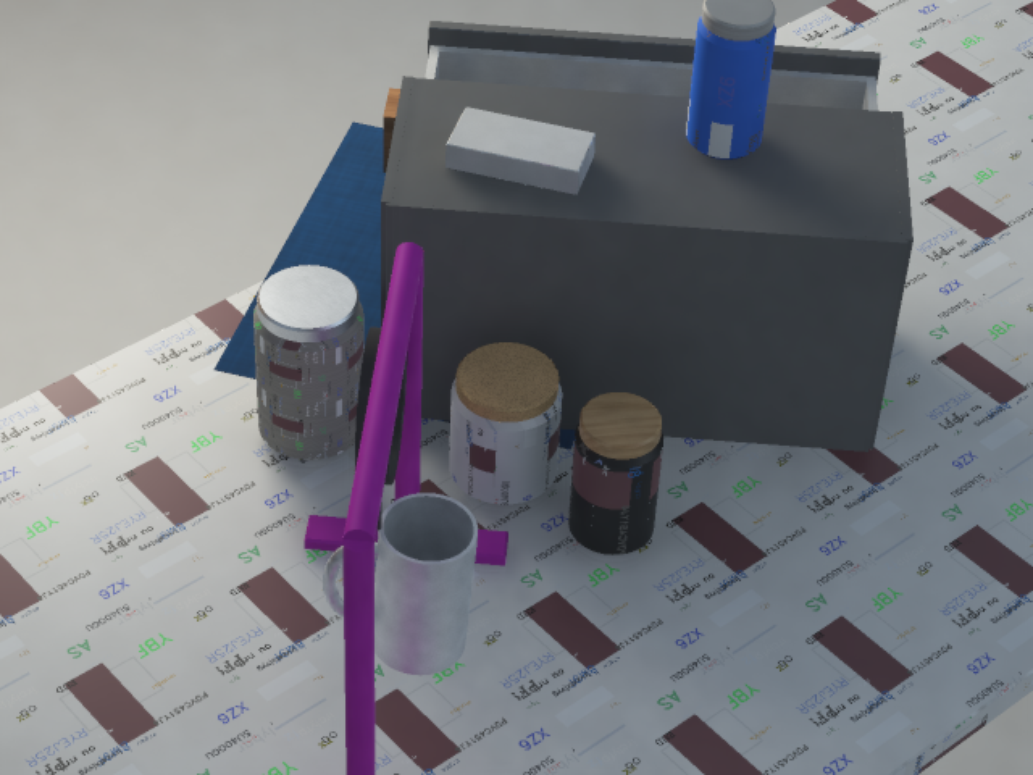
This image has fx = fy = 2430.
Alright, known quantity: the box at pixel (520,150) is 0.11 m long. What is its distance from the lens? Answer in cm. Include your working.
True span ≈ 11.0 cm (your figure)
Edges: (451, 136), (590, 165)
Apparent span = √((590 - 451)² + (165 - 136)²) = 142 px
Depth = focal length × true span / apparent span = 2430 × 11.0 / 142 = 188.2 cm
